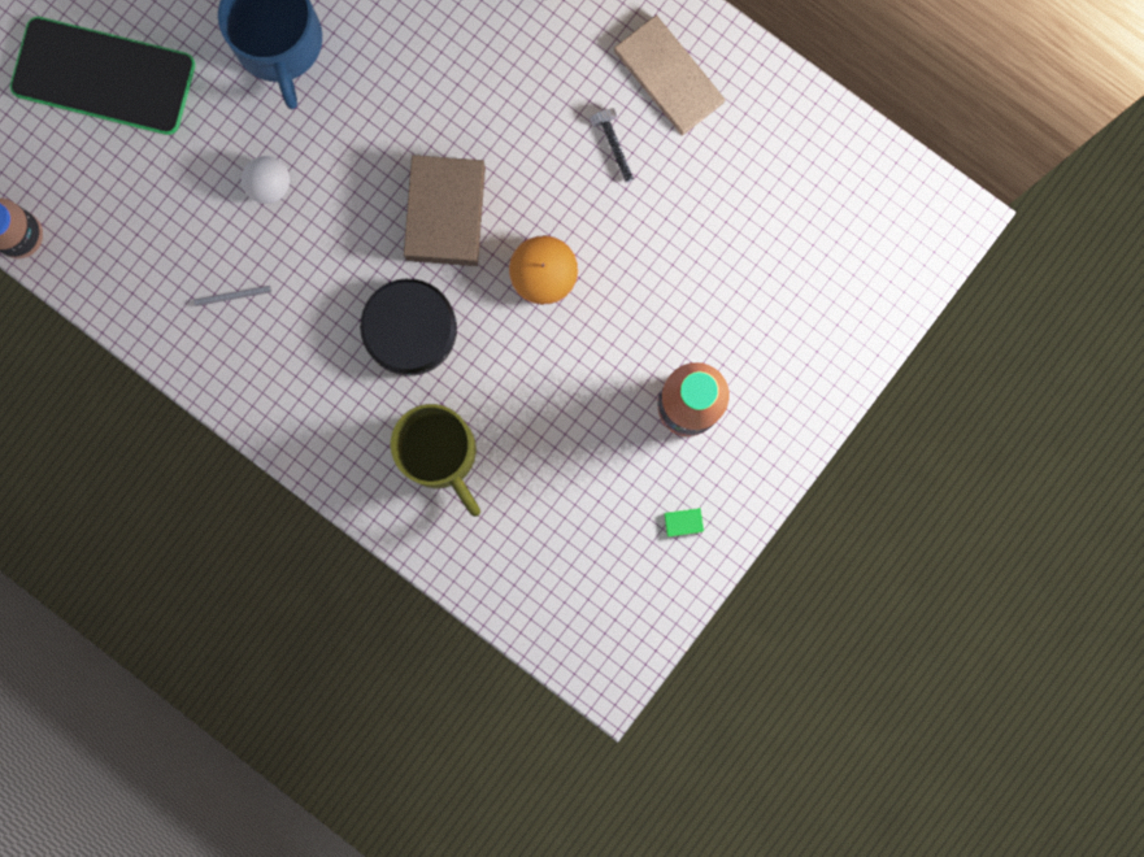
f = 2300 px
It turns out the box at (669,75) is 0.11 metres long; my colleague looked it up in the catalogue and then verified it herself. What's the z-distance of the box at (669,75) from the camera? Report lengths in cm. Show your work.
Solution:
True size = 11.0 cm, as given
Edges: (634, 32), (704, 118)
Apparent size = √((704 - 634)² + (118 - 32)²) = 111 px
Depth = focal length × true size / apparent size = 2300 × 11.0 / 111 = 227.9 cm
